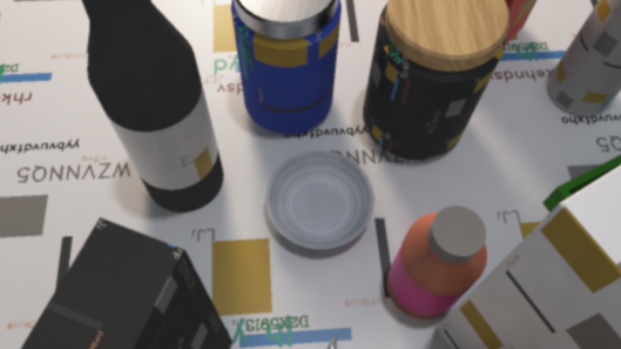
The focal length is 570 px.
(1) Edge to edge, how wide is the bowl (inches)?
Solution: Approx. 3.1 inches.
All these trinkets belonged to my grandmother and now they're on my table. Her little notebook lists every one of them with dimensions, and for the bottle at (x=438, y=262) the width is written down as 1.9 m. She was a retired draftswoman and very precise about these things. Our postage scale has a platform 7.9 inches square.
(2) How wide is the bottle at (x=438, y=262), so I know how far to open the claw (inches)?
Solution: About 1.9 inches, going by the photo. Is 1.9 m a typo?
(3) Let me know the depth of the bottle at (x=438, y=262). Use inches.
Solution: Approx. 12.7 inches.
